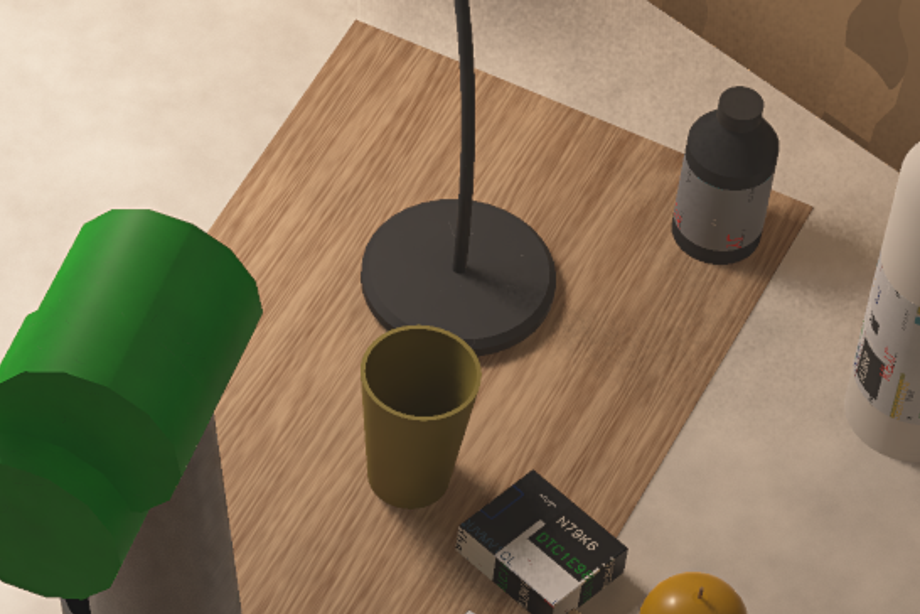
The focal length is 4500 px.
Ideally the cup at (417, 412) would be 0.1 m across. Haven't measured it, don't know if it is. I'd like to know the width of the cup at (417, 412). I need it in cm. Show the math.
Distance from the camera ≈ 287.3 cm
Endpoints: (364, 417), (469, 417)
Size in pixels = 469 - 364 = 105 px
Actual size = distance from the camera · size in pixels / focal length = 287.3 · 105 / 4500 = 6.7 cm
